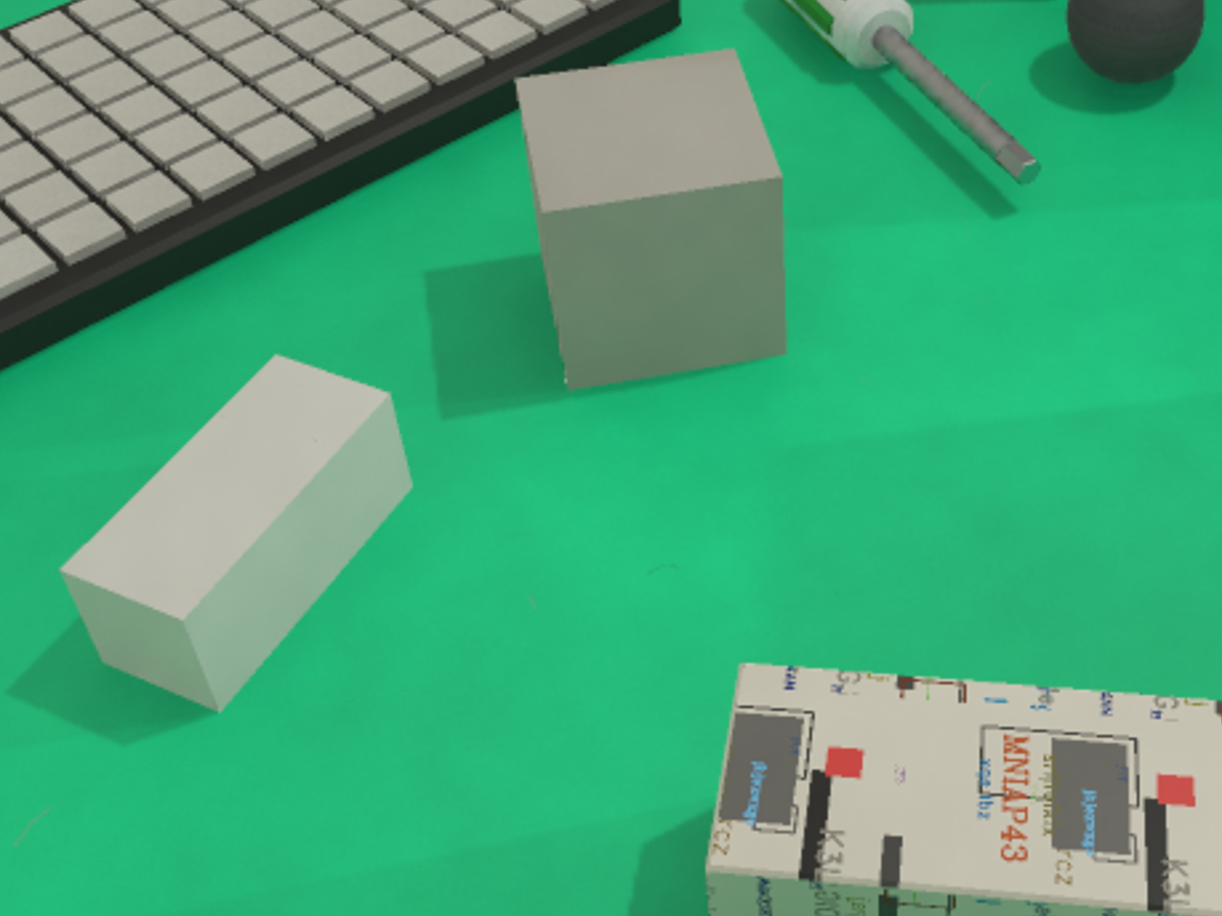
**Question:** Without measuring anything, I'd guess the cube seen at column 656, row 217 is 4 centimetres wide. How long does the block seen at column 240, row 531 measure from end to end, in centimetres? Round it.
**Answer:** 8

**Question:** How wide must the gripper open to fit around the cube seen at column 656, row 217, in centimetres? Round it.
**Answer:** 6

